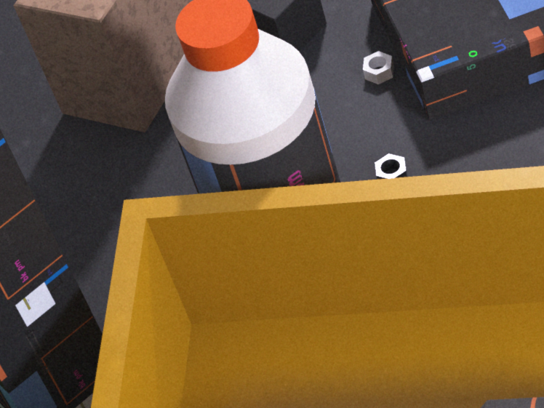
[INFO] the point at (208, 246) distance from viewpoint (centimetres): 69
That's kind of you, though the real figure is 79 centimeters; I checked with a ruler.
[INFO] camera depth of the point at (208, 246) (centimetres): 79
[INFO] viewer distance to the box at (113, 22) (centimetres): 88
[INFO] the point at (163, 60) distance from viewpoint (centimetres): 93
